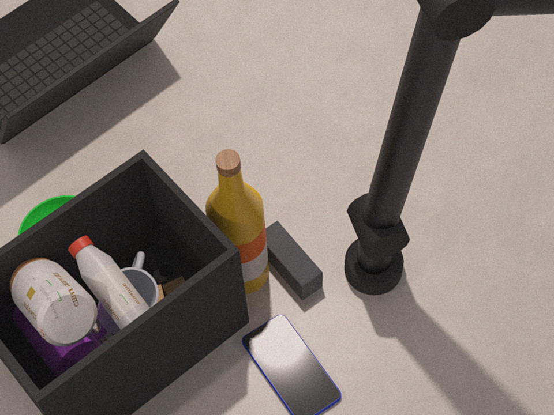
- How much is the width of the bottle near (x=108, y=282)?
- 0.04 m
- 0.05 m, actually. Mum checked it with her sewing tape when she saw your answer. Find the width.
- 0.05 m
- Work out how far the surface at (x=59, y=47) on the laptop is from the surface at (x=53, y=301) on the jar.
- 0.72 m
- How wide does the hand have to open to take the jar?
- 0.08 m
